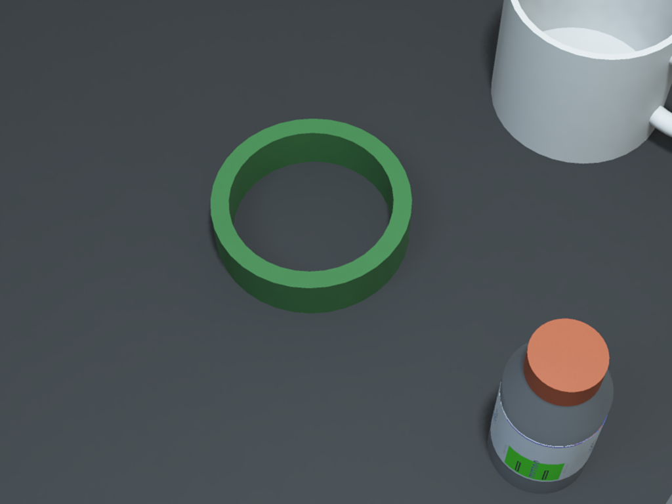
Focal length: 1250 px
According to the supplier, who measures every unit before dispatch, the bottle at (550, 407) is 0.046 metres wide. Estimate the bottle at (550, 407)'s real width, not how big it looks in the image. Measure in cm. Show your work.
Actual size ≈ 4.6 cm, as given
So the width is 4.6 cm.
